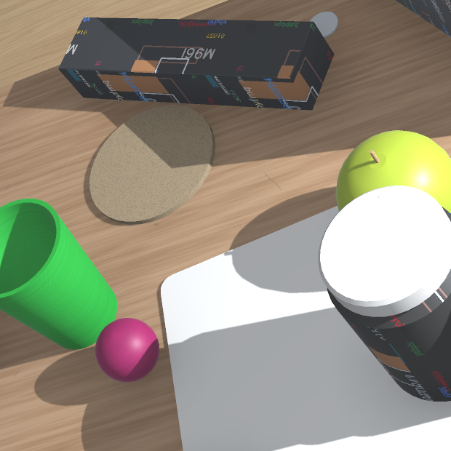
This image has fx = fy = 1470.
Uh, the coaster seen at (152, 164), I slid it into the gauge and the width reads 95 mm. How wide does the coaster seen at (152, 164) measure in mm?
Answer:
95 mm
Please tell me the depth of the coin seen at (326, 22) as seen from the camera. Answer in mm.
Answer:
1020 mm
